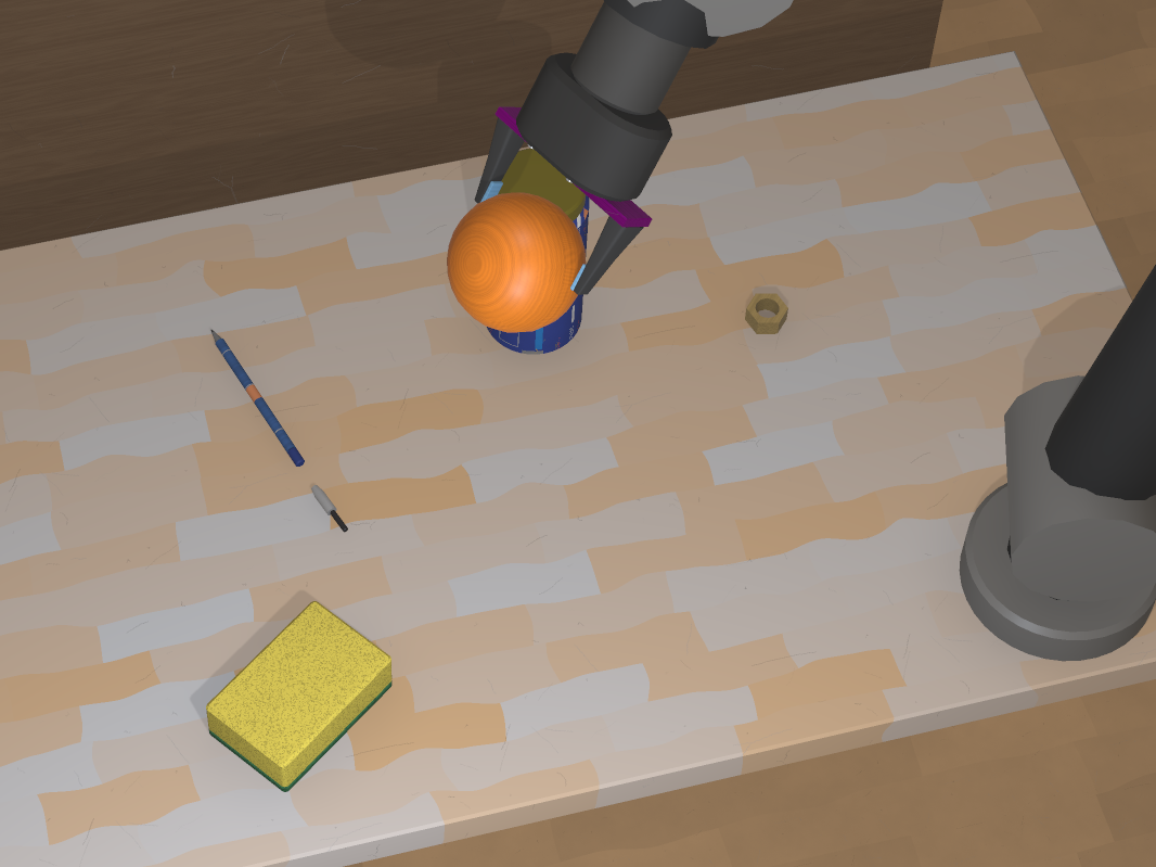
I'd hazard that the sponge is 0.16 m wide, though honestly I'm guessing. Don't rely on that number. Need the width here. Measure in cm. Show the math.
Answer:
Distance ~ 193.6 cm
Edge pixels: (258, 653), (341, 736)
Size in the image = sqrt((341 - 258)**2 + (736 - 653)**2) = 117 px
Focal length ~ 3030 px
Physical size = distance * size in the image / focal length = 193.6 * 117 / 3030 = 7.5 cm
